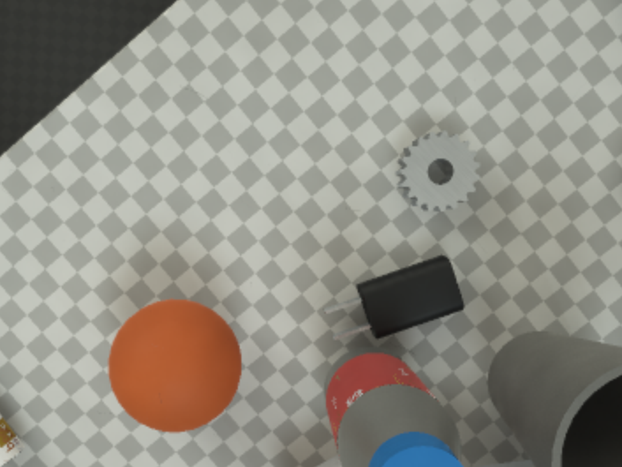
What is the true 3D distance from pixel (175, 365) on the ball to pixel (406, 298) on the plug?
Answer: Around 10.6cm.
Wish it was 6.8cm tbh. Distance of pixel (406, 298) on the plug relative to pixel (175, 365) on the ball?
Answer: Around 10.6cm.
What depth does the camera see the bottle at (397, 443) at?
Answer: Around 20.7cm.
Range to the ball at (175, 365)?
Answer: Around 25.3cm.
